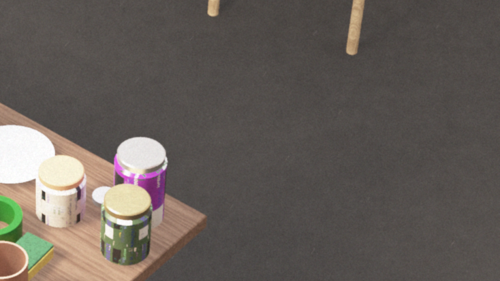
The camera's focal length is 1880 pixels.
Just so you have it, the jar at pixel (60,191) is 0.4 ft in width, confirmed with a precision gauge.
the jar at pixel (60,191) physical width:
0.4 ft
